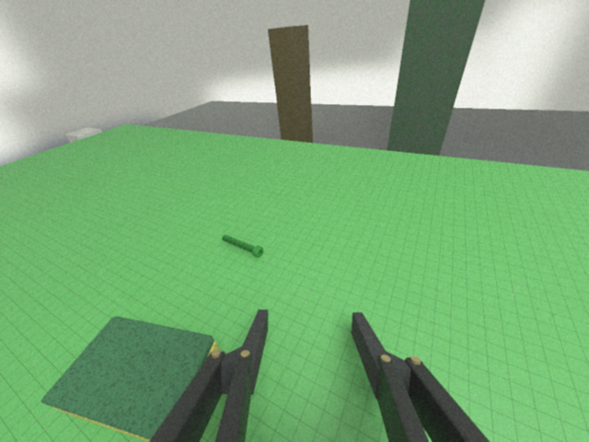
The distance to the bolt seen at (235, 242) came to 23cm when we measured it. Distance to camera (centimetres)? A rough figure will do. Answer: 23cm
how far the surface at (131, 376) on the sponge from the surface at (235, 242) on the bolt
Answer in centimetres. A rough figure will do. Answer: 12cm
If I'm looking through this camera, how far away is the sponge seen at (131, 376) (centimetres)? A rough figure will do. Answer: 13cm
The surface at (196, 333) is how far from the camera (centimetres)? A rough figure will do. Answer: 14cm
